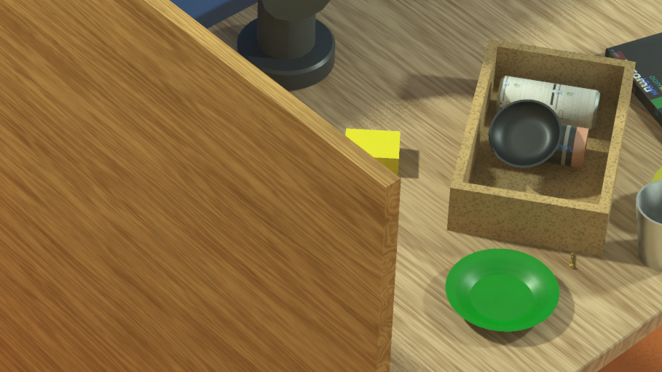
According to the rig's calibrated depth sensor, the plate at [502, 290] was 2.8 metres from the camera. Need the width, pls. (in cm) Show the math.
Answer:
Distance from the camera = 280.0 cm (as stated)
Edges: (446, 289), (558, 289)
Apparent size = 558 - 446 = 112 px
Focal length: about 2270 px
Physical size = distance from the camera * apparent size / focal length = 280.0 * 112 / 2270 = 13.8 cm
